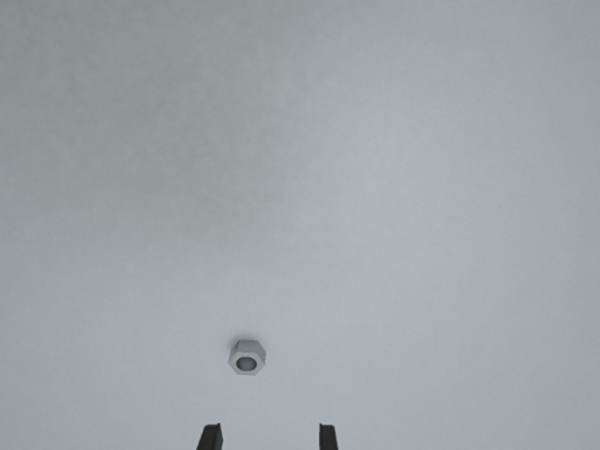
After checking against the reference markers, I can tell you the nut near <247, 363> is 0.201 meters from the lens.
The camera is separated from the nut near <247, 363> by 0.201 meters.
